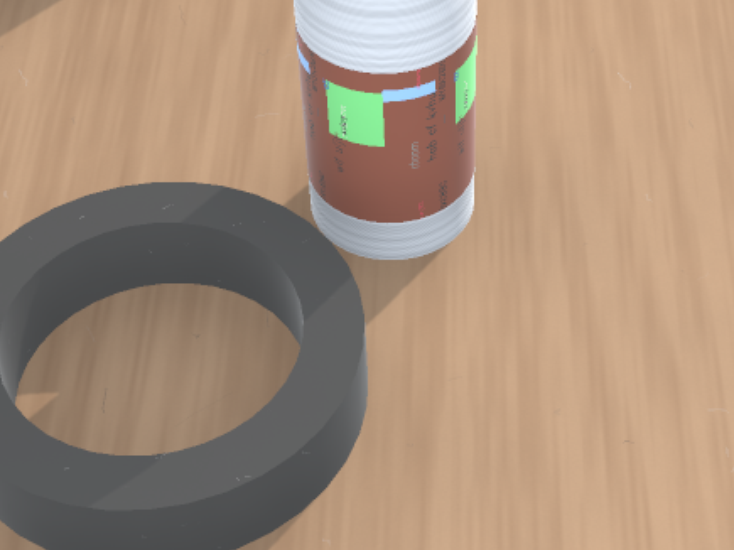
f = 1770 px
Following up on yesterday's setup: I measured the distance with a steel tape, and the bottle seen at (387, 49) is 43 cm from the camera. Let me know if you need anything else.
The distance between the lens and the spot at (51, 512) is 41 cm.
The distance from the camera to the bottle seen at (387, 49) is 43 cm.
